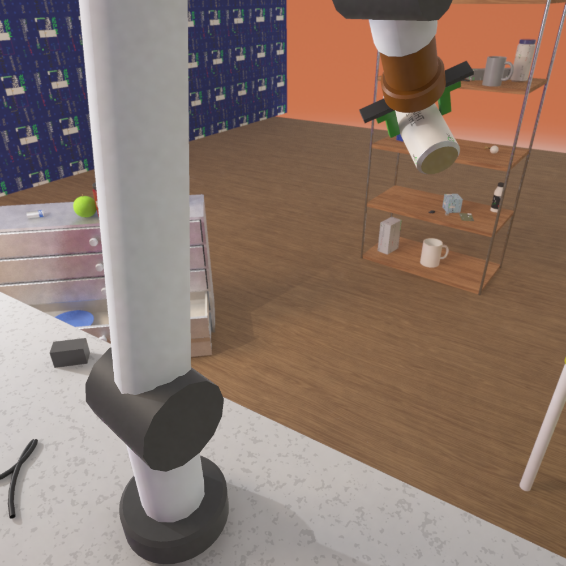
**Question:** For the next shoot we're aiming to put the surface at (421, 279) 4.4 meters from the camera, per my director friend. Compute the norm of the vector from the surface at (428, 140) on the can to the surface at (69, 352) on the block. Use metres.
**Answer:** 0.574 meters

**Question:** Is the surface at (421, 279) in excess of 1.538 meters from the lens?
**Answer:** yes

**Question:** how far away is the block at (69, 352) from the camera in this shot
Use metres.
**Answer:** 0.709 meters

